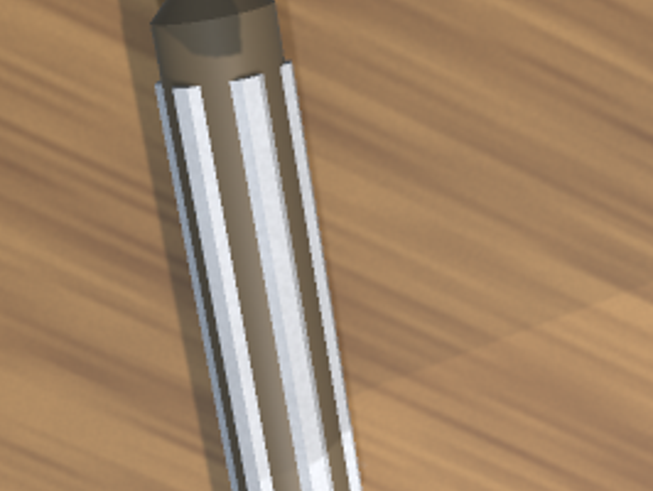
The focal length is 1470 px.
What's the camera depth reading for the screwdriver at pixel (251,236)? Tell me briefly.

The depth is 166mm.

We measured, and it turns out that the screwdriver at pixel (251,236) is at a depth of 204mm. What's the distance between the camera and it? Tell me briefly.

No need to estimate: it's 204mm.

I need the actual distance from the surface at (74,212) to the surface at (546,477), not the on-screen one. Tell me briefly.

Straight line: 86mm.

